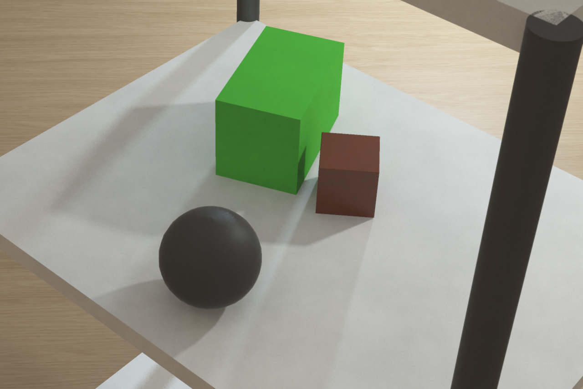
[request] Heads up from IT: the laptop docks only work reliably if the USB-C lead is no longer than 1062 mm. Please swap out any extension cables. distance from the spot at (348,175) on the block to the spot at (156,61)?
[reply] Looks like 709 mm.
